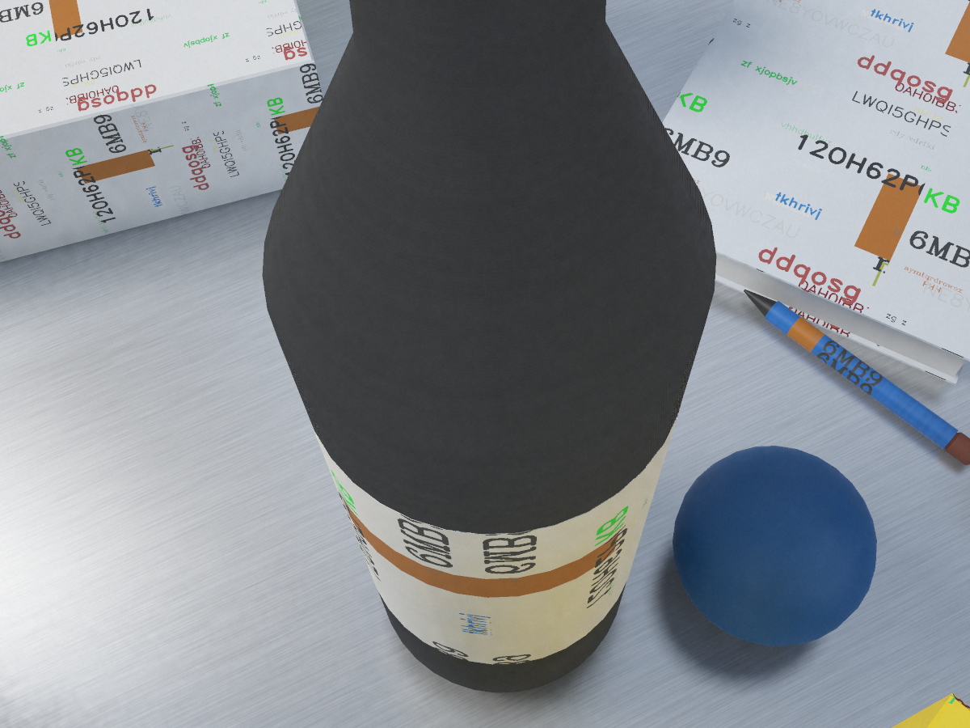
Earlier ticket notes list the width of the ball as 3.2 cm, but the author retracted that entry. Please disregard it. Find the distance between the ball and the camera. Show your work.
Physical span ≈ 5.5 cm
Opposite edges: (702, 473), (846, 618)
Apparent span = sqrt((846 - 702)^2 + (618 - 473)^2) = 204 px
Focal length ≈ 1160 px
Depth = focal length * physical span / apparent span = 1160 * 5.5 / 204 = 31.3 cm
